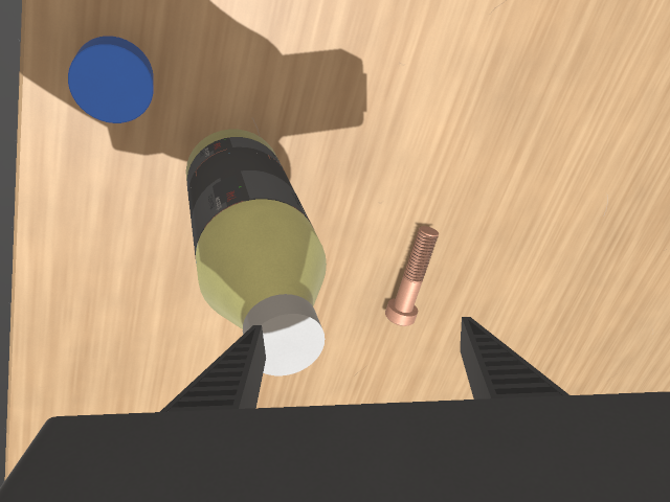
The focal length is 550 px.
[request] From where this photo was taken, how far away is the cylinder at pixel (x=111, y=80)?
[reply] About 0.286 m
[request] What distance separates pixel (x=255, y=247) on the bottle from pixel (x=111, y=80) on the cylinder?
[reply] About 0.131 m
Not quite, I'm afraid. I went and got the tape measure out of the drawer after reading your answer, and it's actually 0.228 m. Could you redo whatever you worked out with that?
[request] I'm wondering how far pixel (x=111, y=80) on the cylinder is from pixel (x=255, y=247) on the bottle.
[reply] 0.228 m
